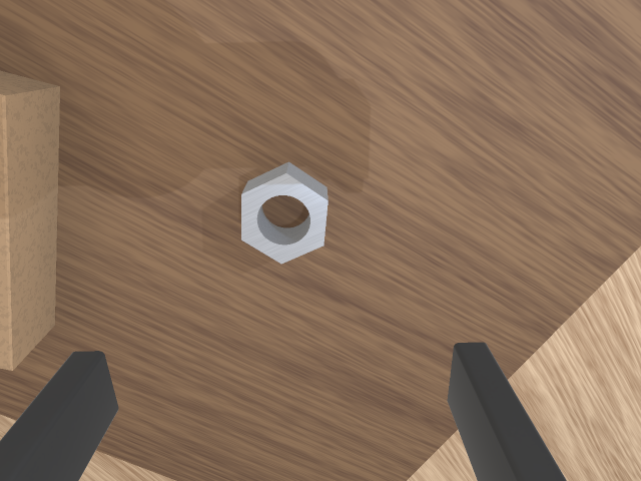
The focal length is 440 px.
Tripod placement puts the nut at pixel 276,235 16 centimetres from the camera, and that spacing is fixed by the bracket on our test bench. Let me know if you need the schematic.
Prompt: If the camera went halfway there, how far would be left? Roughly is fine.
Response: 8 centimetres

